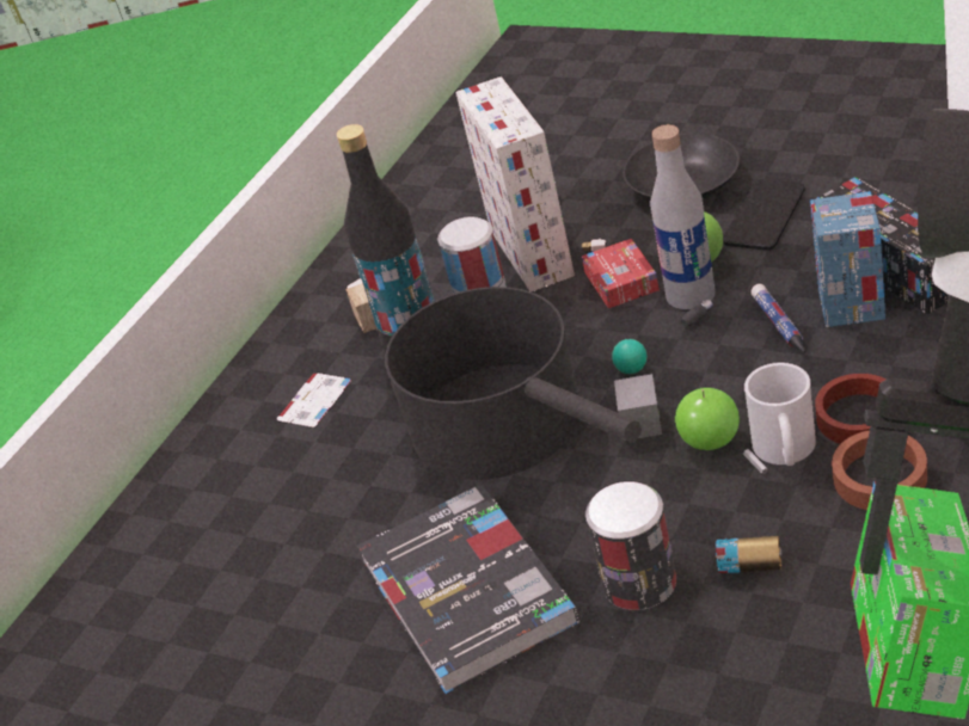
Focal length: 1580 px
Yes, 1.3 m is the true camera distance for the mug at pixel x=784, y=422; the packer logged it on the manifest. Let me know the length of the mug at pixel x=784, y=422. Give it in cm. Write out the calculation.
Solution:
Depth = 130.0 cm, as given
Edge pixels: (775, 363), (785, 463)
Size in pixels = √((785 − 775)² + (463 − 363)²) = 100 px
Physical size = depth × size in pixels ÷ focal length = 130.0 × 100 ÷ 1580 = 8.2 cm
